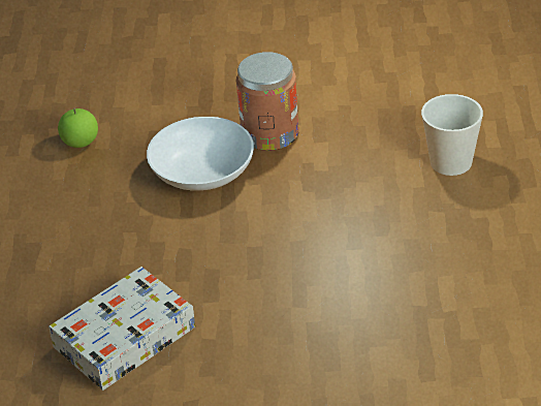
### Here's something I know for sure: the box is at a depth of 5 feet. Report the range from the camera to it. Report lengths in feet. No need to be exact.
5

